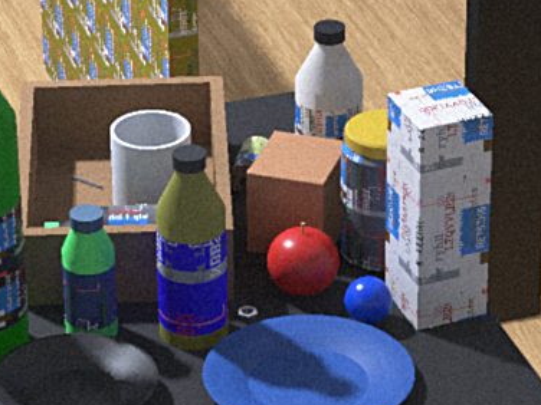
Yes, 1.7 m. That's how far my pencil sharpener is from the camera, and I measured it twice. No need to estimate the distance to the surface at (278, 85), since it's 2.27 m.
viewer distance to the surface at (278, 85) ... 2.27 m
